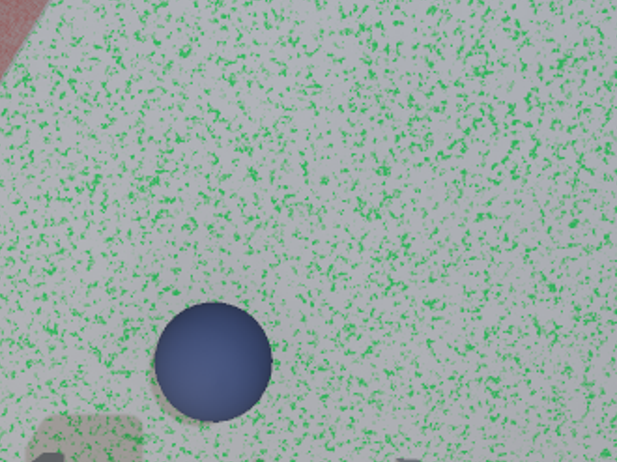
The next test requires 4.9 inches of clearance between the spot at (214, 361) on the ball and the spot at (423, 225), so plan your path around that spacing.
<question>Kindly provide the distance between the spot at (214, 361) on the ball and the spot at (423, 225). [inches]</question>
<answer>4</answer>
